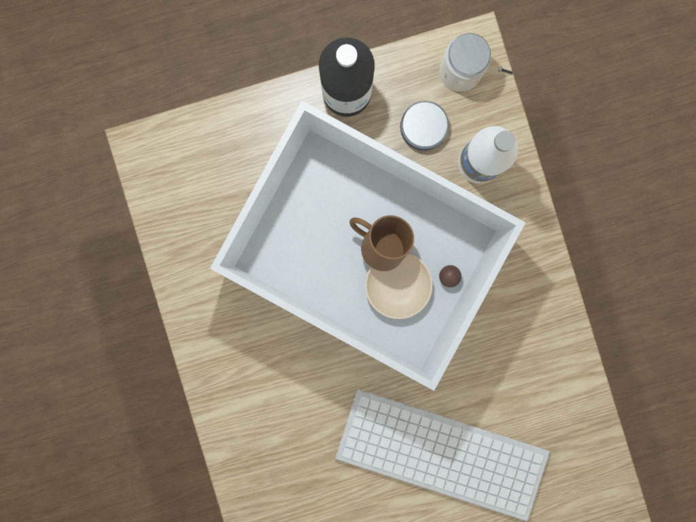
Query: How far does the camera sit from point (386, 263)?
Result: 1.7 m.
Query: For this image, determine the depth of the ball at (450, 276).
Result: 1.76 m.
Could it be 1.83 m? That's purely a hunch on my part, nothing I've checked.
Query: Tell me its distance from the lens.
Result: 1.76 m.
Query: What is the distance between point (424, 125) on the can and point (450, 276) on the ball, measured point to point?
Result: 0.27 m.
